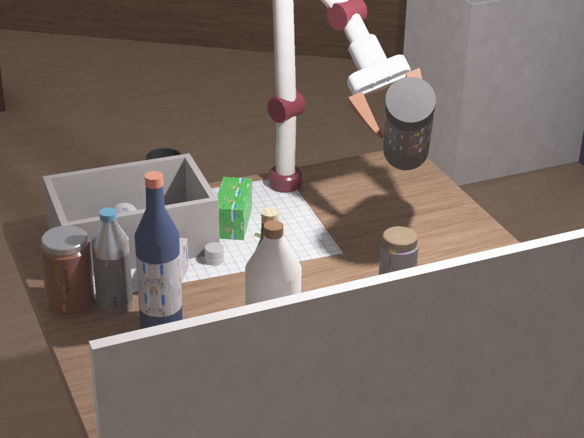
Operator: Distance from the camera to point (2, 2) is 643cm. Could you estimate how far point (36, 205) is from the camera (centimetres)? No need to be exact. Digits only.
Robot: 488
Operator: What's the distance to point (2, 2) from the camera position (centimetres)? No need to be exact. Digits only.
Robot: 643
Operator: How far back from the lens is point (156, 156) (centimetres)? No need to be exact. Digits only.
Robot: 299
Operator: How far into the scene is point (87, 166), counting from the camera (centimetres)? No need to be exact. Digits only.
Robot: 517
